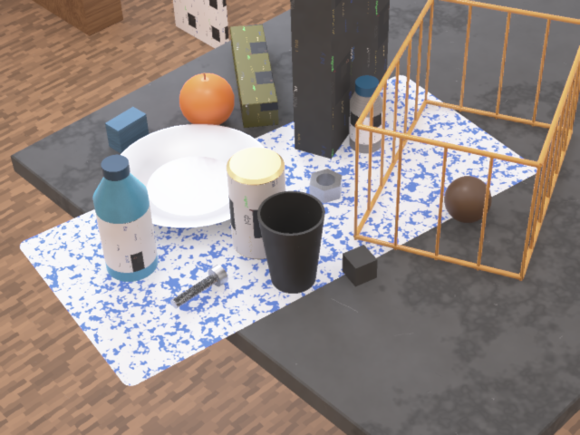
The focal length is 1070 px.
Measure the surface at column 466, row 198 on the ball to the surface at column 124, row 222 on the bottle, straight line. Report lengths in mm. 399 mm
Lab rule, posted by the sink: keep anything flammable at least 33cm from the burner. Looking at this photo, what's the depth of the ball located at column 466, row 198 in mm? 1263 mm
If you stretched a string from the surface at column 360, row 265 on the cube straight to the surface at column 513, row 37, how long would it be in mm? 575 mm
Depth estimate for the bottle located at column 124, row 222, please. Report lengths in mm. 1180 mm
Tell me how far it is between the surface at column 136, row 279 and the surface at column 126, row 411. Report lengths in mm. 834 mm
